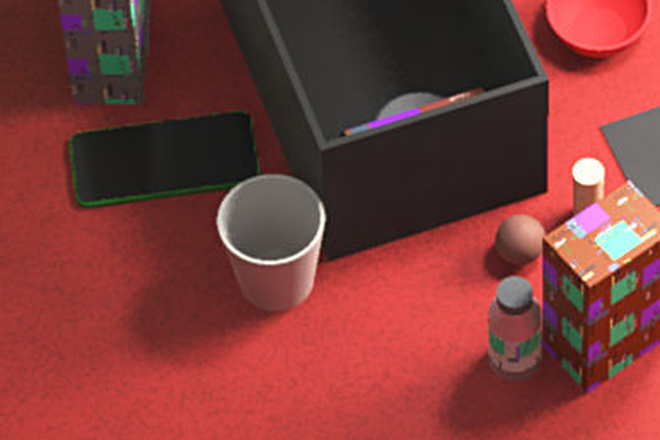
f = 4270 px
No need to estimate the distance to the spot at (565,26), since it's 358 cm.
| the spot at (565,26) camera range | 358 cm |
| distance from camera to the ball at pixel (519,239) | 343 cm |
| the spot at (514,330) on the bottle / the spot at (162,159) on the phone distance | 36 cm |
